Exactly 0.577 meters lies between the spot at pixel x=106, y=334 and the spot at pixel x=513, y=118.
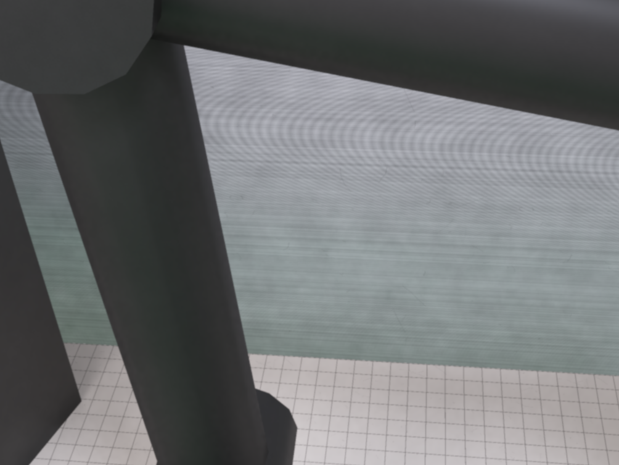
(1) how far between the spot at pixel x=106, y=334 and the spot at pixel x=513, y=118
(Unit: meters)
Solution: 0.577 meters.
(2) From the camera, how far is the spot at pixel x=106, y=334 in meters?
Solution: 1.122 meters.
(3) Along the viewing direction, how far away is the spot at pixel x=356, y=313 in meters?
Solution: 1.047 meters.
